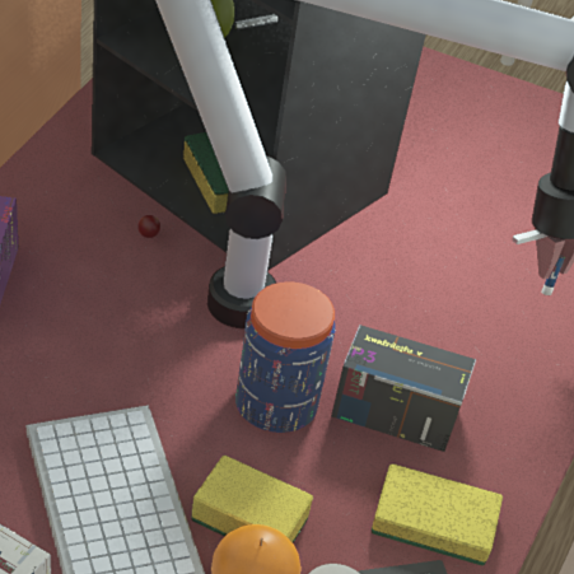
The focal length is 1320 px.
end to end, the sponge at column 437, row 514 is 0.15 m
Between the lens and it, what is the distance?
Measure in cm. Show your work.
Physical size = 15.0 cm (given)
Edge pixels: (381, 498), (494, 531)
Apparent size = √((494 - 381)² + (531 - 498)²) = 118 px
Distance = focal length · physical size / apparent size = 1320 · 15.0 / 118 = 167.8 cm
